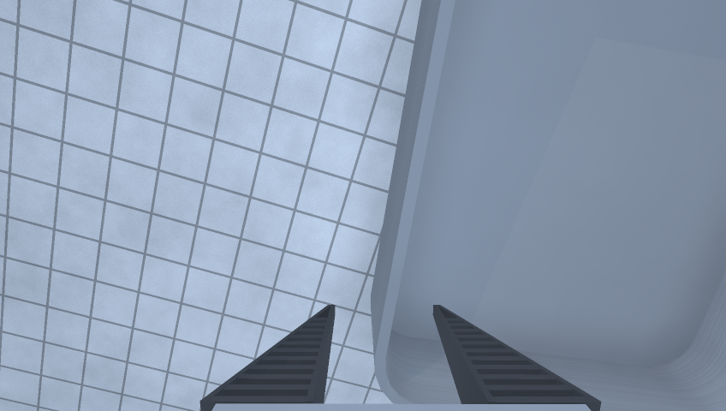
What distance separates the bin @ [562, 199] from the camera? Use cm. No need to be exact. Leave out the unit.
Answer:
20
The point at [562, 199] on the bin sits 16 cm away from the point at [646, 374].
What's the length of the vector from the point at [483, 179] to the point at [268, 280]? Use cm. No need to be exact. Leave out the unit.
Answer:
17
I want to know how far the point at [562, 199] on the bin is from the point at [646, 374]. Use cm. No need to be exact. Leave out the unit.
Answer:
16
